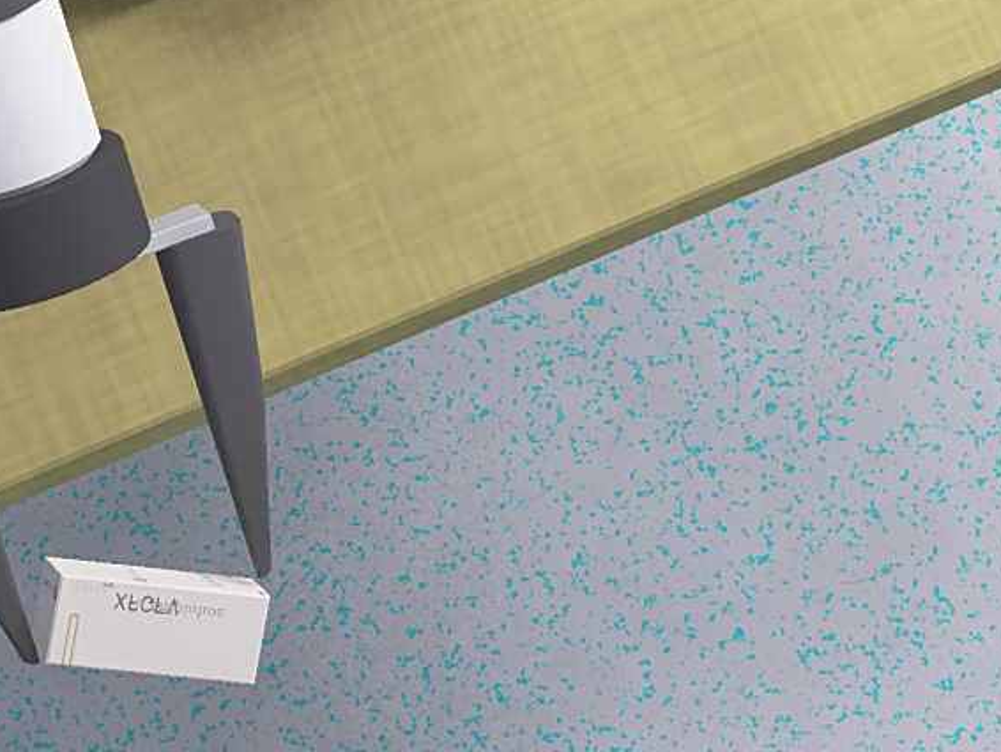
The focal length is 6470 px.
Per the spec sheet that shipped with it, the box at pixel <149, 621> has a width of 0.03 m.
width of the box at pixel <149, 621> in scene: 0.03 m.
